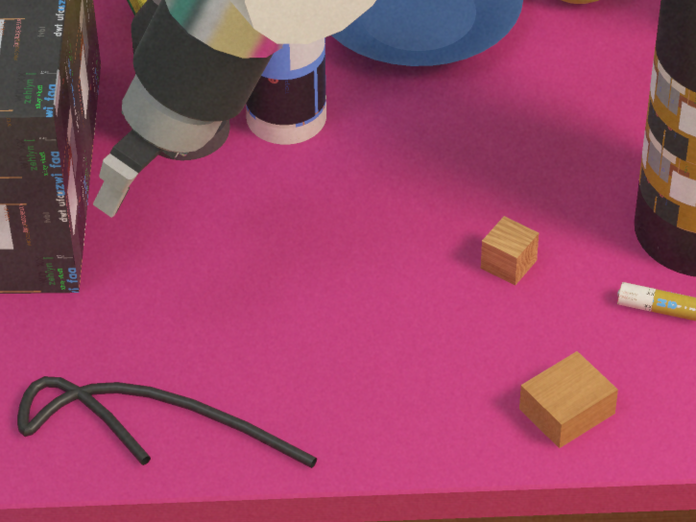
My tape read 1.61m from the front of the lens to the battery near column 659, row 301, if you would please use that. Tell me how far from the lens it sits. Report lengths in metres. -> 1.61m
